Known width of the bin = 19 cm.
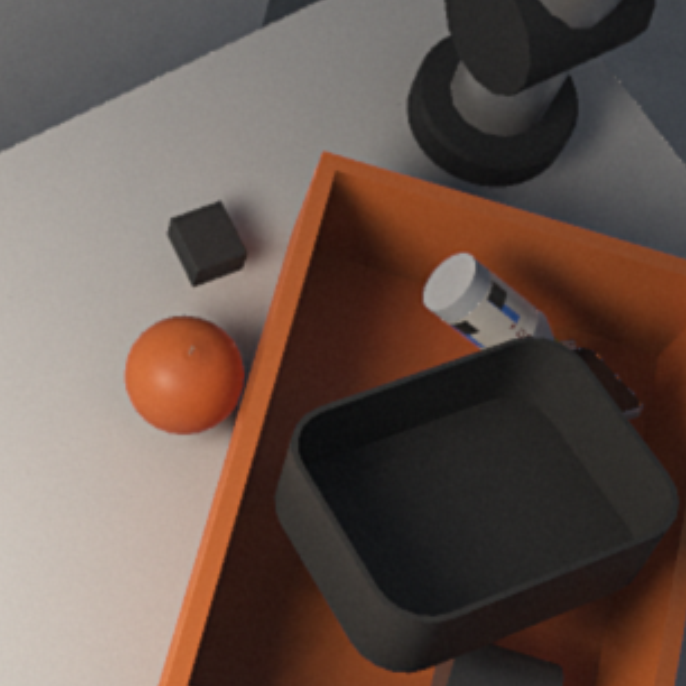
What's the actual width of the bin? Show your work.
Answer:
Actual span = 19.0 cm (from the question)
So the width is 19.0 cm.
